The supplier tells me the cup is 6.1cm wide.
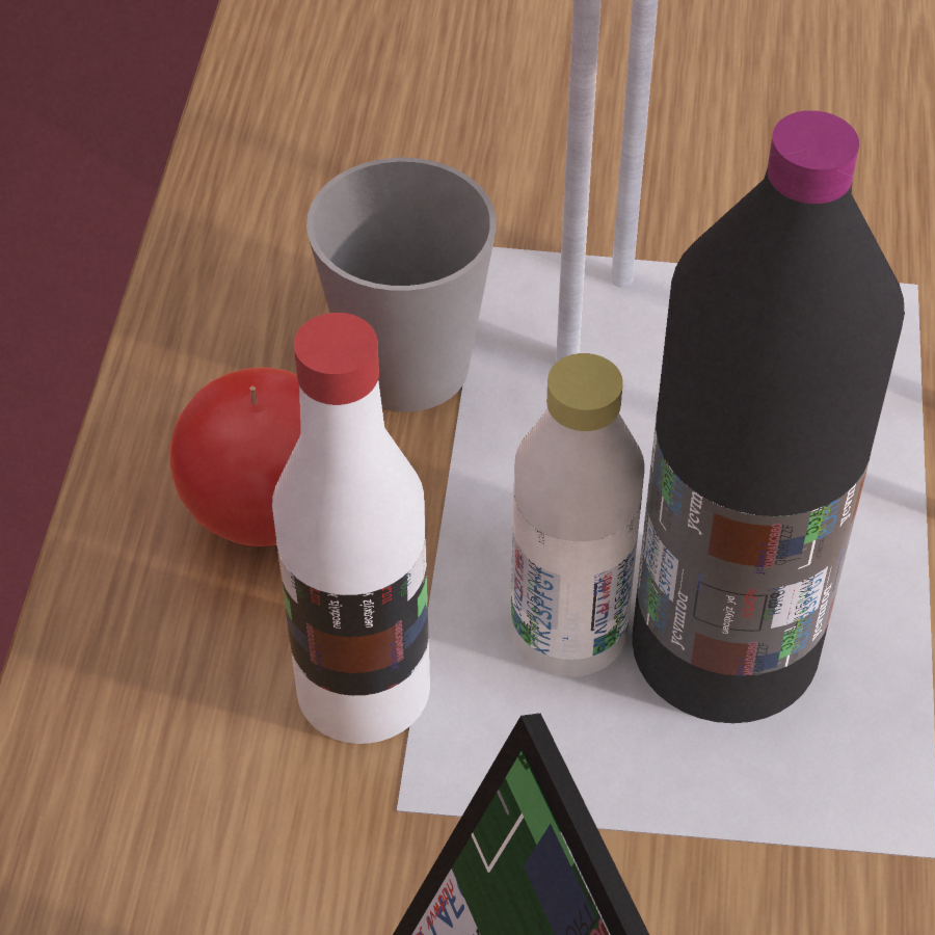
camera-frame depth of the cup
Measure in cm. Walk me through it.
True span = 6.1 cm (your figure)
Opposite edges: (327, 305), (489, 259)
Span in pixels = sqrt((489 - 327)^2 + (305 - 259)^2) = 168 px
Focal length: about 1980 px
Depth = focal length * true span / span in pixels = 1980 * 6.1 / 168 = 71.9 cm
